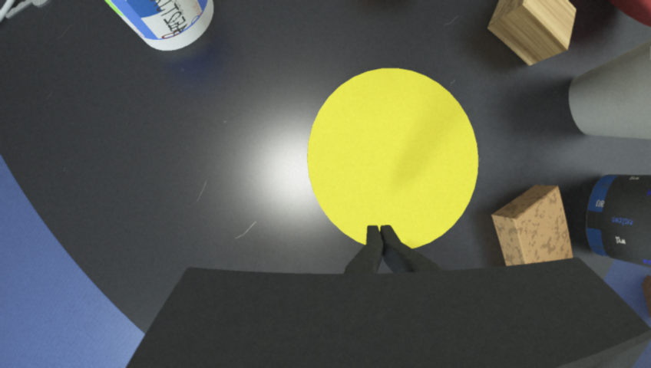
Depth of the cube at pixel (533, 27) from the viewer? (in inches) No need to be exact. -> Approximately 6 in
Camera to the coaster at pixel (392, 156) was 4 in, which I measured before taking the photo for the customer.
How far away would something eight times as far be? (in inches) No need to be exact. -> 32 in
